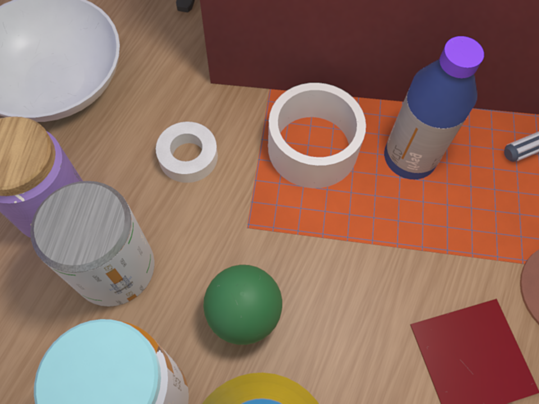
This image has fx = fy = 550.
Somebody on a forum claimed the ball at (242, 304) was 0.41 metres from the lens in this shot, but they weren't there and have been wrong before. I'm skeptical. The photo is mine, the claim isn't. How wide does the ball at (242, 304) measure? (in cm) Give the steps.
Distance ≈ 44.7 cm
Edge pixels: (214, 333), (271, 276)
Size in the image = √((271 - 214)² + (333 - 276)²) = 81 px
Actual size = distance · size in the image / focal length = 44.7 · 81 / 550 = 6.6 cm
